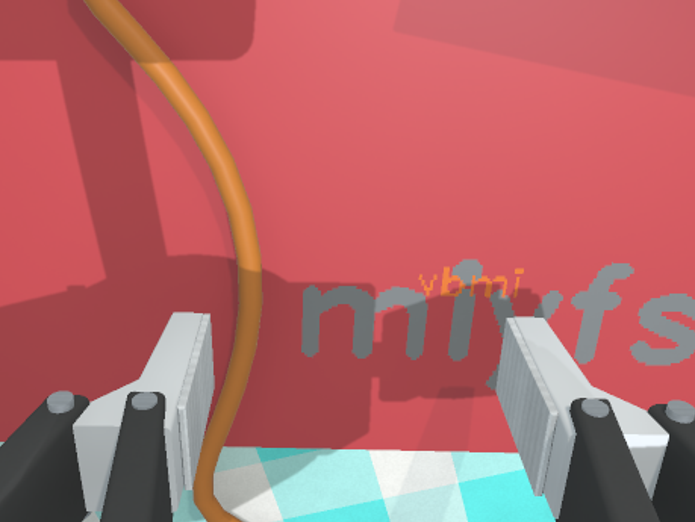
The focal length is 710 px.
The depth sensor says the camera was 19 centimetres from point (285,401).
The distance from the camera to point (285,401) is 19 centimetres.
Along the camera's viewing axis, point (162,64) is 14.5 centimetres out.
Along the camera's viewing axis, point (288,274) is 17.4 centimetres out.
